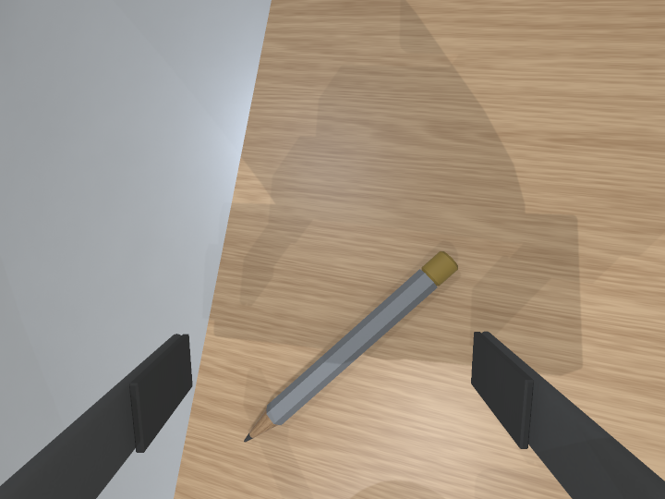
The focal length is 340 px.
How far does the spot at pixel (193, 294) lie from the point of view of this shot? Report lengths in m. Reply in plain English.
Along the camera's viewing axis, the spot at pixel (193, 294) is 0.174 metres out.

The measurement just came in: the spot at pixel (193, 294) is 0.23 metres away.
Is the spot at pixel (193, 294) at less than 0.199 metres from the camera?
no

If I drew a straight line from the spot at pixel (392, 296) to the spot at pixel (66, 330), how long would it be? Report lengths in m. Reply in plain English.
A straight line from the spot at pixel (392, 296) to the spot at pixel (66, 330) would be 0.235 metres long.

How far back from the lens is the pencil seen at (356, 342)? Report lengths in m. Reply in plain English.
Seen from the camera, the pencil seen at (356, 342) lies at a depth of 0.19 metres.

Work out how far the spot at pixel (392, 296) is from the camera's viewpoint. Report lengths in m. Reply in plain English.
The camera sees the spot at pixel (392, 296) at a depth of 0.192 metres.

